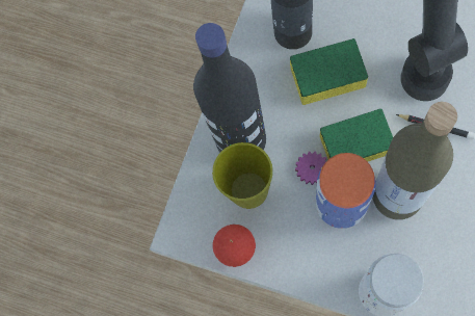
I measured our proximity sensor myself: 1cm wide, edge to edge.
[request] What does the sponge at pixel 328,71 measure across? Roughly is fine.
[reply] 7cm
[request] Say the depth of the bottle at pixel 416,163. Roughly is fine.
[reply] 68cm
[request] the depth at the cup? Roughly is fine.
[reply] 90cm
